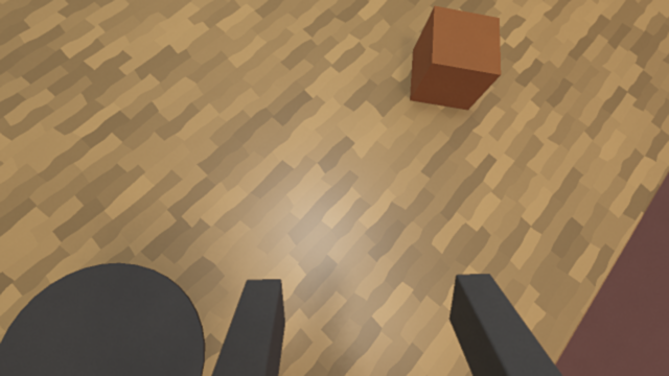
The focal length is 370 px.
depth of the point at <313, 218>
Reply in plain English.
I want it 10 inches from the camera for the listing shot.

The depth of the point at <313, 218> is 8.5 inches.

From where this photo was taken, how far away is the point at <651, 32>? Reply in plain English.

Seen from the camera, the point at <651, 32> lies at a depth of 11.5 inches.

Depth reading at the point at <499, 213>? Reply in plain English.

The distance between the lens and the point at <499, 213> is 9.1 inches.

